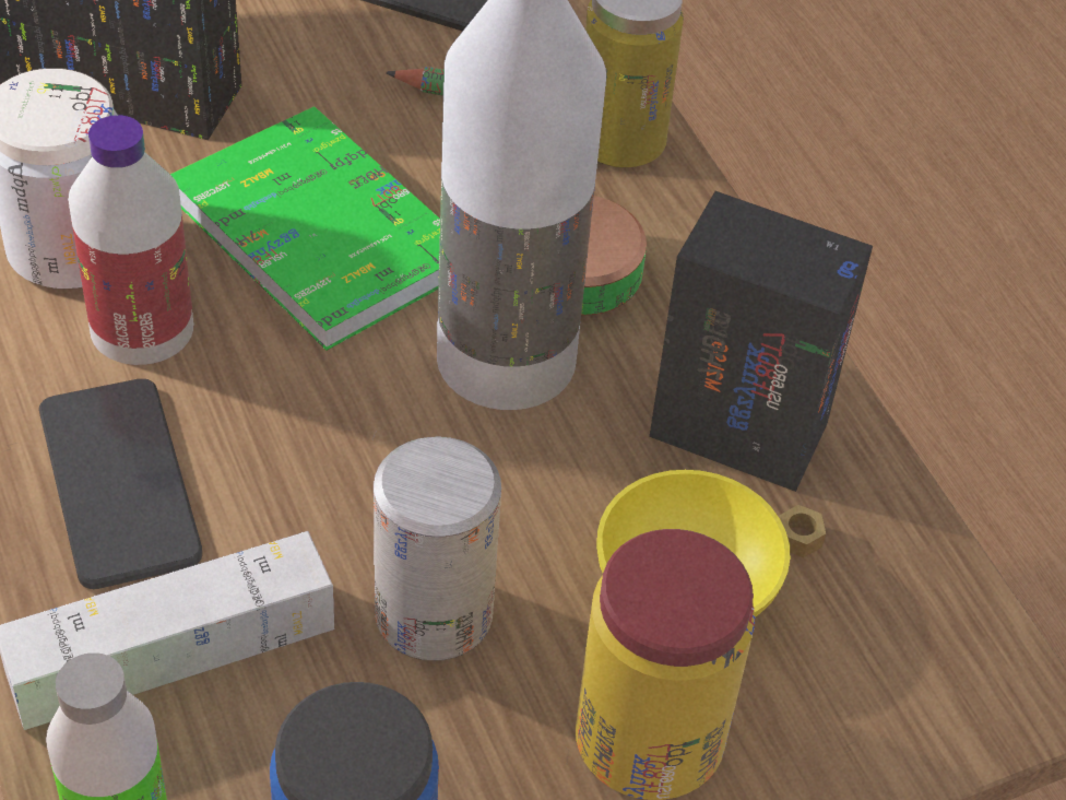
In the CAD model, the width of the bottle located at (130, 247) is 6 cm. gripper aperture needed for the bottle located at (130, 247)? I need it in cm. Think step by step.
Actual span = 6.0 cm (from the question)
There's nothing to calculate: the width is 6.0 cm.
